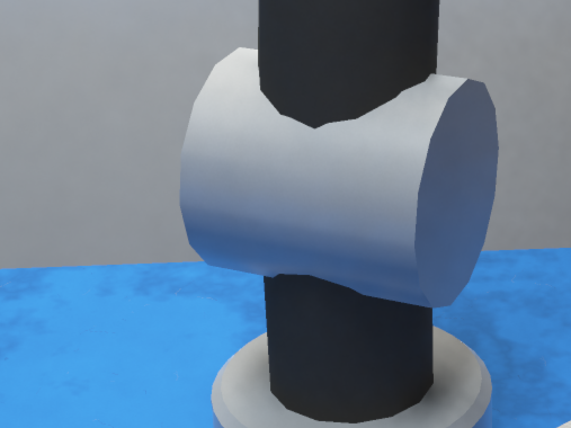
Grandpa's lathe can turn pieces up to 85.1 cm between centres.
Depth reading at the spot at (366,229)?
About 55.2 cm
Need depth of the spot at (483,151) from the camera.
About 59.6 cm
